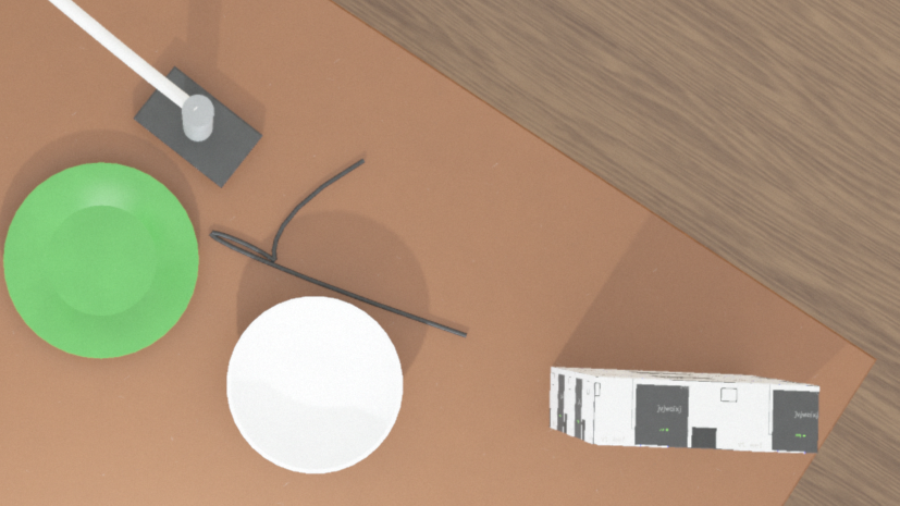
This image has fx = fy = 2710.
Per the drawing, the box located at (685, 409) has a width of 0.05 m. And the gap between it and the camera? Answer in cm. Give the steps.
Real size = 5.0 cm (from the question)
Opposite edges: (682, 447), (686, 372)
Size in pixels = √((686 - 682)² + (447 - 372)²) = 75 px
Distance from the camera = focal length · real size / size in pixels = 2710 · 5.0 / 75 = 180.7 cm
